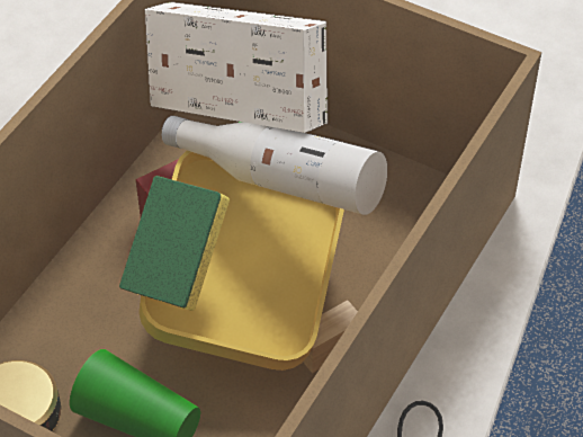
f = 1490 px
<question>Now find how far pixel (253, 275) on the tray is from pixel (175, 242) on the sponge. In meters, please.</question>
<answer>0.11m</answer>
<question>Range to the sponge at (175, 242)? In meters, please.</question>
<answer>1.39m</answer>
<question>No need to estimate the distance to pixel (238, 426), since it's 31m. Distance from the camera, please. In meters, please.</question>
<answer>It looks closer to 1.45m, so I'd double-check that 31m.</answer>
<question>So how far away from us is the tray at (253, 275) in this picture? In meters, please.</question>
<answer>1.47m</answer>
